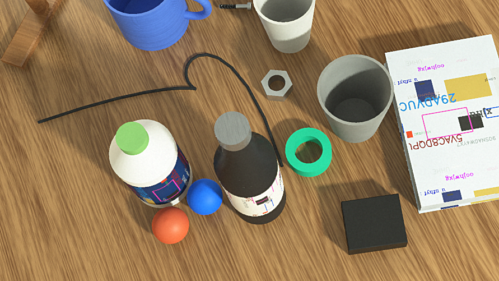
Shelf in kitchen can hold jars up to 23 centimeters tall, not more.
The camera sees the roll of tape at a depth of 88 centimeters.
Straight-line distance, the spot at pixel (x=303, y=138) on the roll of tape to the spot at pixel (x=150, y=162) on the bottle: 19 centimeters.
